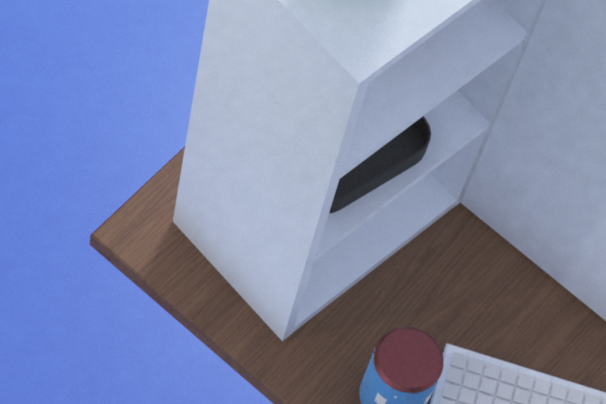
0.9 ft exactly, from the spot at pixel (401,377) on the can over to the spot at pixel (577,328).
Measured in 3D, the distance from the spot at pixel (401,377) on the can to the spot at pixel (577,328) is 0.9 ft.
